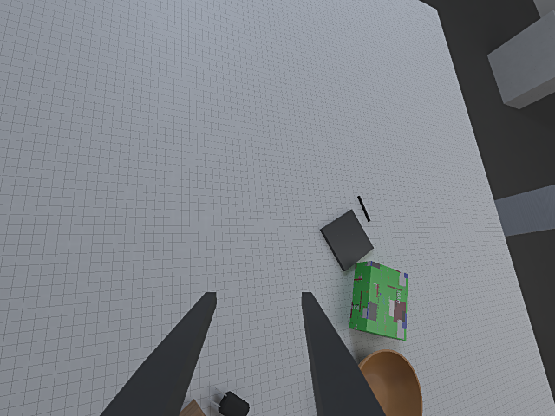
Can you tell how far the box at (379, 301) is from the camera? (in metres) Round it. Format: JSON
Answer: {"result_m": 0.44}
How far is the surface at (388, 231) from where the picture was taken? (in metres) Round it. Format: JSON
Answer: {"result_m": 0.55}
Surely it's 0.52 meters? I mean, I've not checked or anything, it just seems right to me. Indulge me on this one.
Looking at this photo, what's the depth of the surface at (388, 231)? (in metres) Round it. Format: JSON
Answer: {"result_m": 0.55}
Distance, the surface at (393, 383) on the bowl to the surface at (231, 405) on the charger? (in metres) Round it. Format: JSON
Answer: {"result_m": 0.27}
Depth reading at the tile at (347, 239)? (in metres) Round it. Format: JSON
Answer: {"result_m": 0.49}
